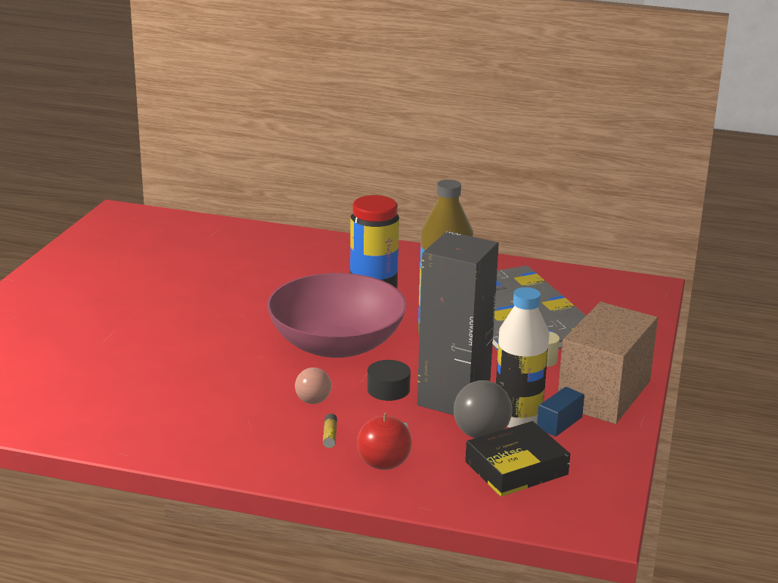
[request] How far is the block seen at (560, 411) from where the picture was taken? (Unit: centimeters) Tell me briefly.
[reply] Roughly 145cm from the viewpoint.
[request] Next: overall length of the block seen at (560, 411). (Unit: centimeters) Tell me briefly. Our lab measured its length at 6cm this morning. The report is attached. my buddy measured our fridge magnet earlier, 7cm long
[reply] 6cm end to end.
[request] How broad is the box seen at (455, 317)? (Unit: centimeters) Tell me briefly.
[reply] 8cm
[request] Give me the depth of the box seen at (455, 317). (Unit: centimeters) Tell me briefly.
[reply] 133cm from the camera.
